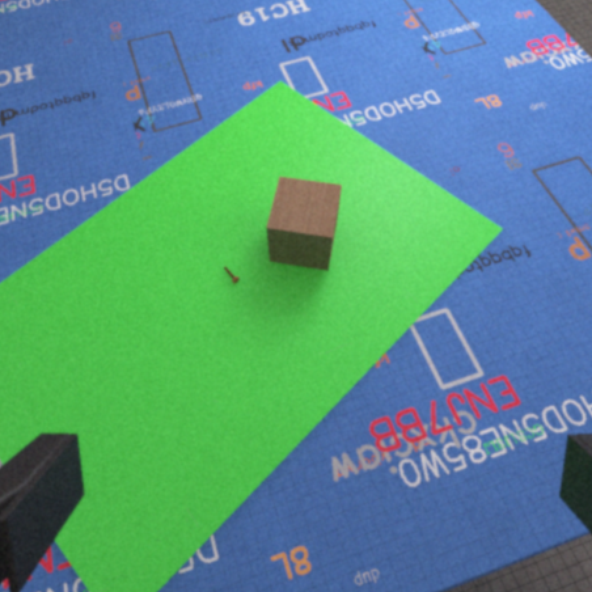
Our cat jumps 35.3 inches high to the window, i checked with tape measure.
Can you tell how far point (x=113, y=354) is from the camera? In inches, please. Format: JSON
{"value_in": 15.8}
